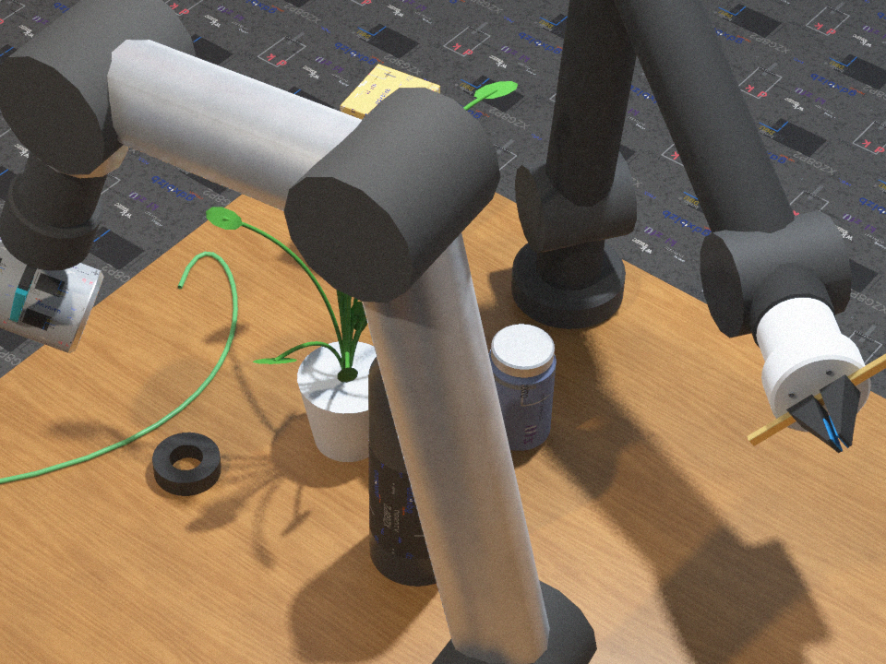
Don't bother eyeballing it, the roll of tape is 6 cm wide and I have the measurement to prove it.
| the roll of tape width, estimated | 6 cm |
